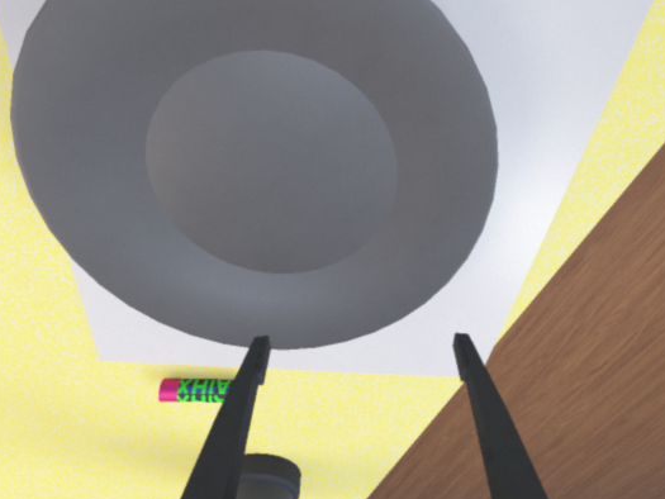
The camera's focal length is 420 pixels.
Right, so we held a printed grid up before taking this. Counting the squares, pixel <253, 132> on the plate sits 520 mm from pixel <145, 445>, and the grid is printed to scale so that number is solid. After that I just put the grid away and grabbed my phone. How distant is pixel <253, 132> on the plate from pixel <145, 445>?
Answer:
520 mm.
